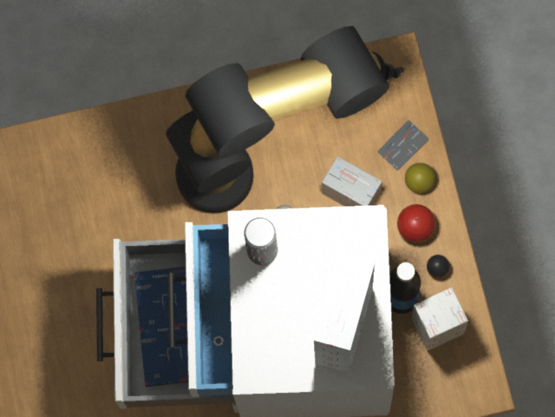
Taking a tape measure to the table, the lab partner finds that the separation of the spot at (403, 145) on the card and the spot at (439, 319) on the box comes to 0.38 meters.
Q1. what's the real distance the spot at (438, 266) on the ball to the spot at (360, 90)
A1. approx. 0.42 meters

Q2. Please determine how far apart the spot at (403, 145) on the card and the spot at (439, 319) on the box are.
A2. 0.38 meters

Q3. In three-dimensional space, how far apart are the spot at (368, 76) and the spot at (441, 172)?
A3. approx. 0.4 meters

